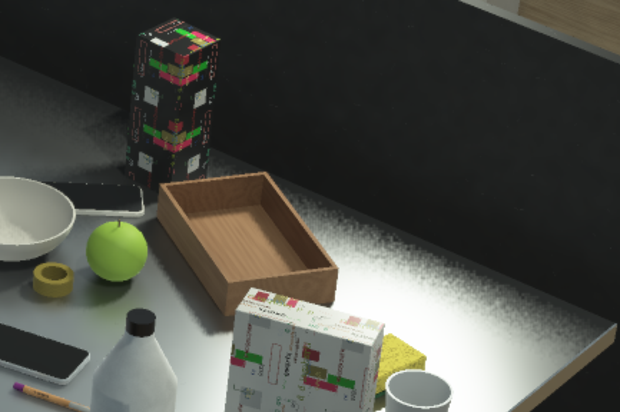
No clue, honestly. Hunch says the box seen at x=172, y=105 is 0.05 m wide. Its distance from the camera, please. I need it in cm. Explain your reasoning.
Physical span ≈ 10.3 cm
Edge pixels: (130, 101), (212, 109)
Span in the image = √((212 − 130)² + (109 − 101)²) = 82 px
Focal length ≈ 3220 px
Distance from the camera = focal length × physical span / span in the image = 3220 × 10.3 / 82 = 404.5 cm
